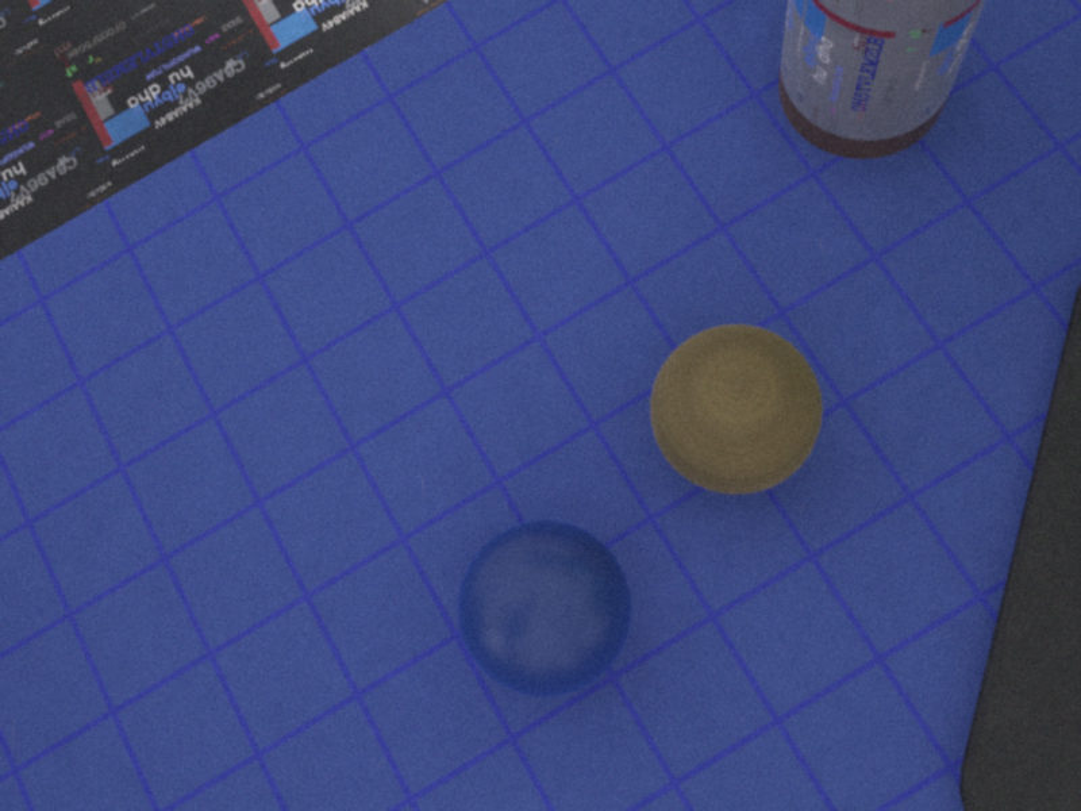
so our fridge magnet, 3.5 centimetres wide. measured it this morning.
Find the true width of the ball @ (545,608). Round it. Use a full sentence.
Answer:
The width across the ball @ (545,608) works out to 5 centimetres.
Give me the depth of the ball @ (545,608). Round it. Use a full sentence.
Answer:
The ball @ (545,608) sits 37 centimetres from the camera.
